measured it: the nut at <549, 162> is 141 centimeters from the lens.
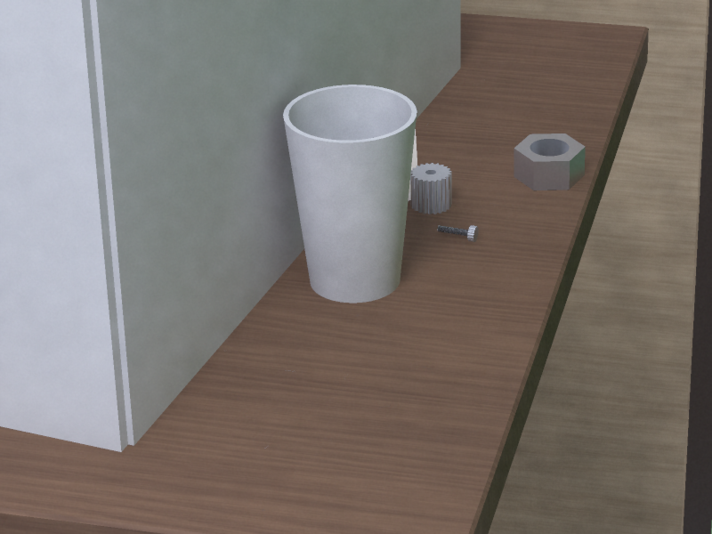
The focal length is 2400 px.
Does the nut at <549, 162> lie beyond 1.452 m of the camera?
no
